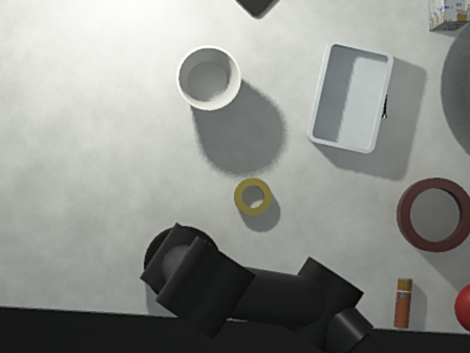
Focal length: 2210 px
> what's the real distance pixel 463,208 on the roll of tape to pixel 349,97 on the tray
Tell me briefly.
I get 0.23 m.
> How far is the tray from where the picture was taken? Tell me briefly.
3.17 m from the camera.
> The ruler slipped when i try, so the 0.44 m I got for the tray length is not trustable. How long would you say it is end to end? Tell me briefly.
I'd put the tray at 0.15 m.
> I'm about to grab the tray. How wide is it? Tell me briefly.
Close to 0.1 m.
